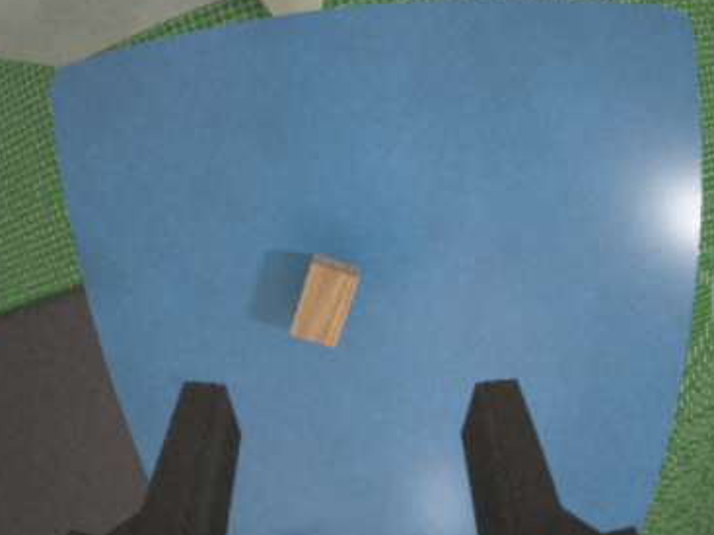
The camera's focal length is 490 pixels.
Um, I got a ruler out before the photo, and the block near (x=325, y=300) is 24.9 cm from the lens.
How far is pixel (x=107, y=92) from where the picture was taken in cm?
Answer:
Approximately 23.2cm.
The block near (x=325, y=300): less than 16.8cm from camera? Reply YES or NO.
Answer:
NO.
